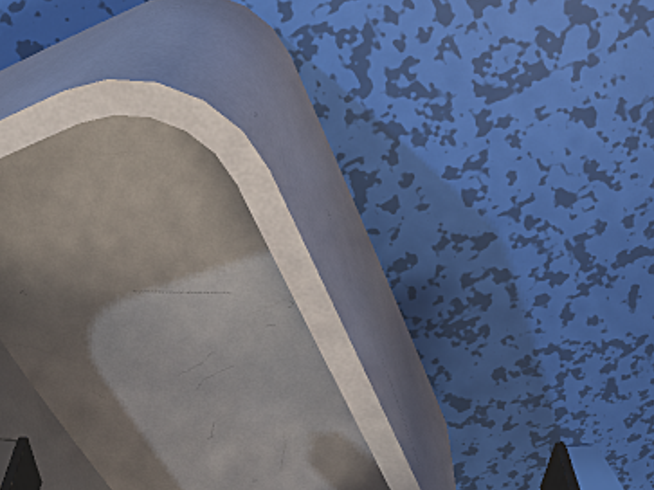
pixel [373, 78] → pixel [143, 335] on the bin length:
9 cm
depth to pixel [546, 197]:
18.3 cm
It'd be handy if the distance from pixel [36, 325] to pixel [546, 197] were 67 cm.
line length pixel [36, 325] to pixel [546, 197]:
13.5 cm
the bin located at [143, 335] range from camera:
20.2 cm
